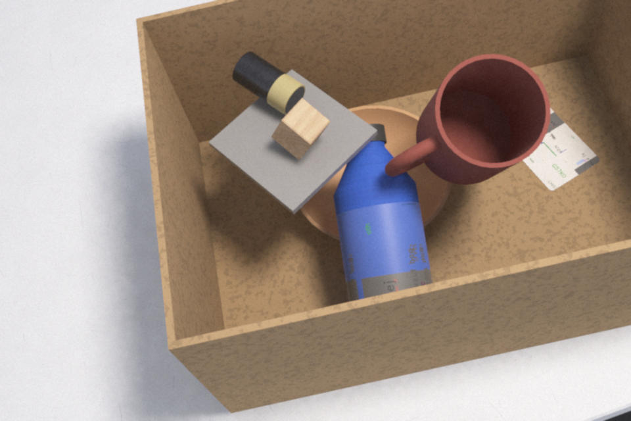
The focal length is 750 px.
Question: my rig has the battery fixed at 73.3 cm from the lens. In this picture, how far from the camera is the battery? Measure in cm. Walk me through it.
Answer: Distance = 73.3 cm (your figure)
No estimate is needed, so the answer is 73.3 cm.
